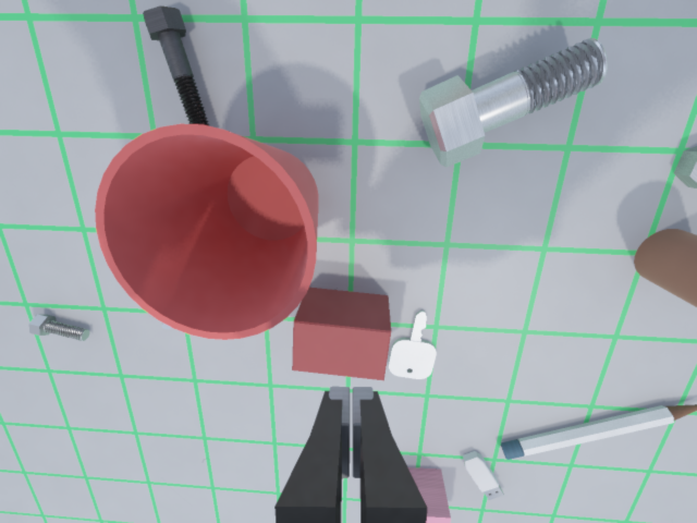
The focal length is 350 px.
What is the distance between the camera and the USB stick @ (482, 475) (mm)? 251 millimeters
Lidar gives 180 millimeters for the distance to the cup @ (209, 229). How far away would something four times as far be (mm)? 720 millimeters
